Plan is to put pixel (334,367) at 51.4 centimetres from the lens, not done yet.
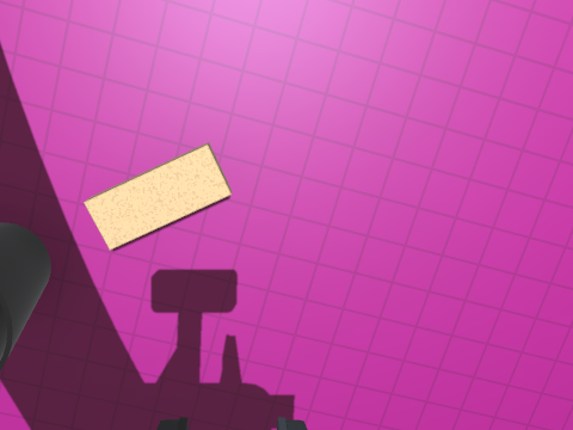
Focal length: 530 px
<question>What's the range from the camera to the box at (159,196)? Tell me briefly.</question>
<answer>36.2 centimetres from the camera.</answer>
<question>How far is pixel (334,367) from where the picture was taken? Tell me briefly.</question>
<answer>Roughly 43 centimetres.</answer>
